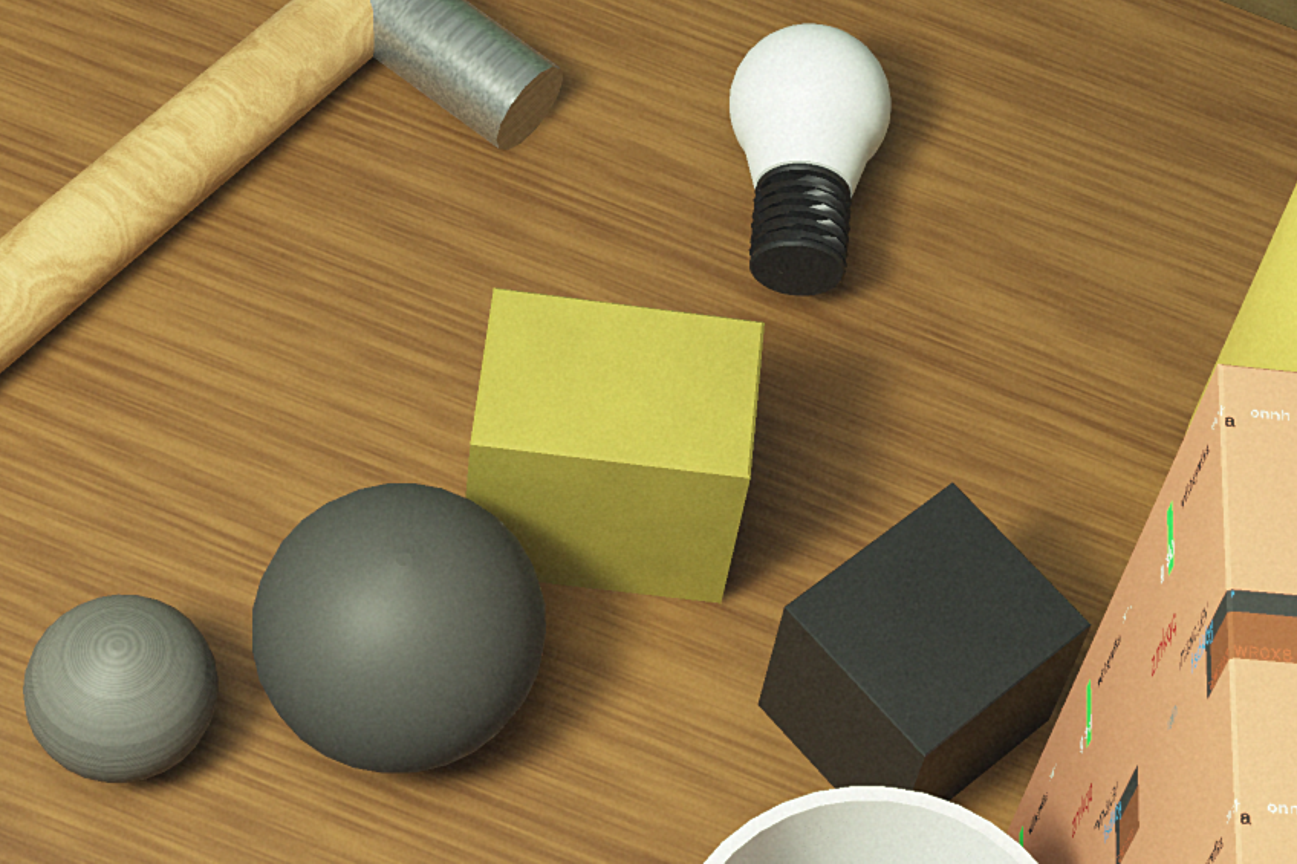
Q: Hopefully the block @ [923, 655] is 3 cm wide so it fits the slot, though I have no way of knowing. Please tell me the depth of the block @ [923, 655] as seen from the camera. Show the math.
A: True span: about 7.3 cm
Edge pixels: (811, 760), (1028, 560)
Apparent span = sqrt((1028 - 811)^2 + (760 - 560)^2) = 295 px
Focal length: about 3210 px
Depth = focal length * true span / apparent span = 3210 * 7.3 / 295 = 79.4 cm
